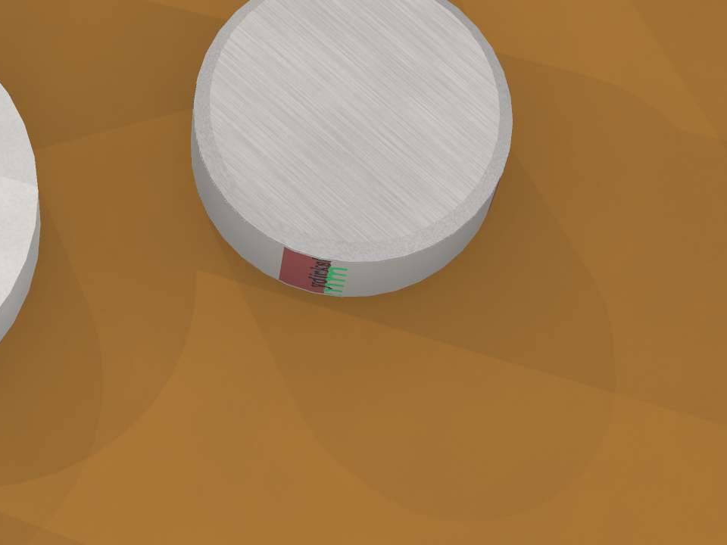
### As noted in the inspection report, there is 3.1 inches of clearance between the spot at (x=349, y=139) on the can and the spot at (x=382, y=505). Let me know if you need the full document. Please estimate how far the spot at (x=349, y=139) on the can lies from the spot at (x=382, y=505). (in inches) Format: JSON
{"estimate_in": 3.1}

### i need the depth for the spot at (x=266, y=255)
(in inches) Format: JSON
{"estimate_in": 22.8}

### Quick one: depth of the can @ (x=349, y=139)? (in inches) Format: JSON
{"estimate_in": 22.6}

